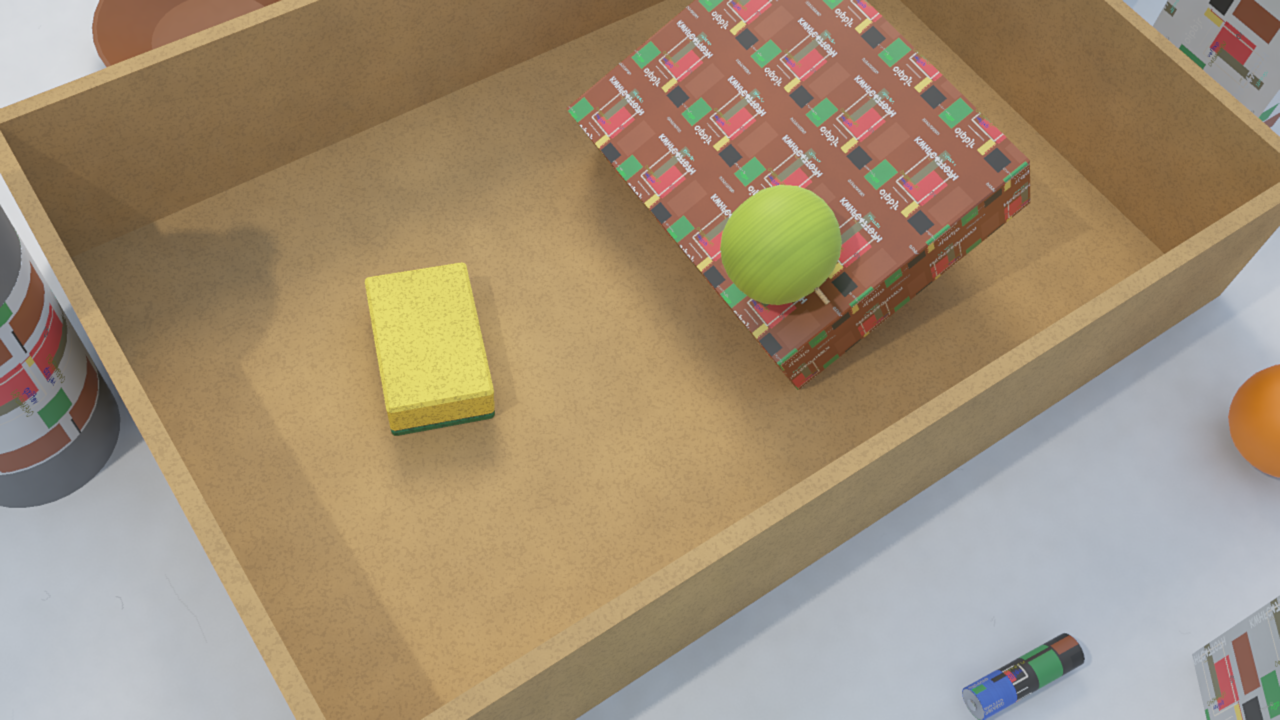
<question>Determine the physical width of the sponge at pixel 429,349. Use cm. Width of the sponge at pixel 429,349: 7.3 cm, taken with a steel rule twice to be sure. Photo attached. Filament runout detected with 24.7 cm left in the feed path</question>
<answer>7.3</answer>
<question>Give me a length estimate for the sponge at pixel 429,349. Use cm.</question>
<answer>11.7</answer>
